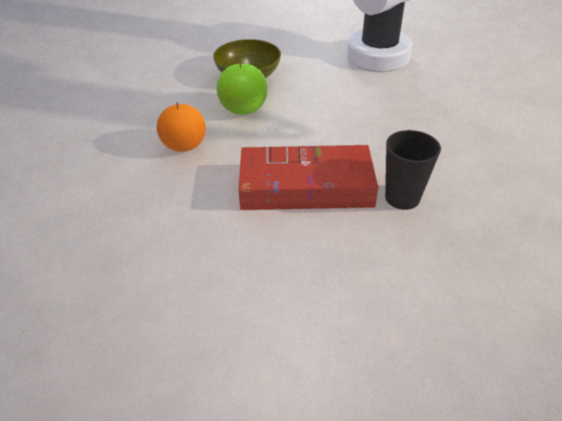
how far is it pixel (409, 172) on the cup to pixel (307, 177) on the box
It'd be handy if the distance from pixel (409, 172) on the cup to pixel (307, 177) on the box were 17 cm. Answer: About 12.9 cm
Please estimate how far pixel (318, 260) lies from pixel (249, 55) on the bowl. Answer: About 50.4 cm
